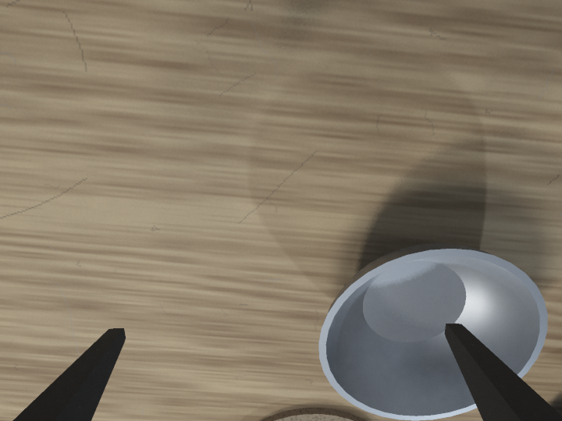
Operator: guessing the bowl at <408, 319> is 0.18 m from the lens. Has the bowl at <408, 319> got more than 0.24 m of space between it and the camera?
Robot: no
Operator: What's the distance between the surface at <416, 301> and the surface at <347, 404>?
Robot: 0.08 m
